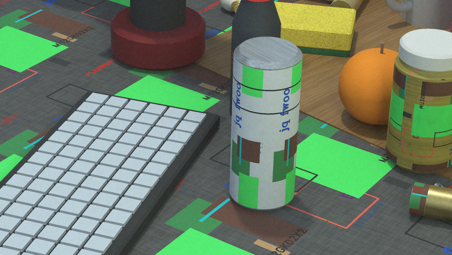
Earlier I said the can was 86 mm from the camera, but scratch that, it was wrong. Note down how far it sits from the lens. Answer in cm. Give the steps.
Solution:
True size ≈ 14.0 cm
Edges: (263, 211), (268, 36)
Size in the image = √((268 - 263)² + (211 - 36)²) = 175 px
Focal length ≈ 1190 px
Distance from the camera = focal length · true size / size in the image = 1190 · 14.0 / 175 = 95.2 cm
